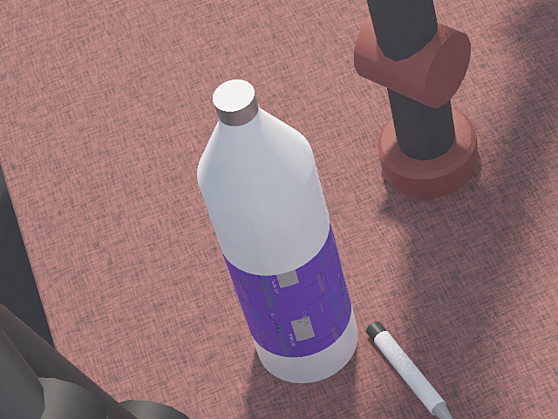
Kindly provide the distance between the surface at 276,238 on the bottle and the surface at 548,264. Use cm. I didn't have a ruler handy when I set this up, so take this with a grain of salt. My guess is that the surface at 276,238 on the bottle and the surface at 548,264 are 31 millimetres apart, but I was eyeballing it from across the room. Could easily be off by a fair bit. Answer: 29.7 centimeters or so.
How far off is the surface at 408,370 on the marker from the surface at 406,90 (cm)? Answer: About 23.2 centimeters.
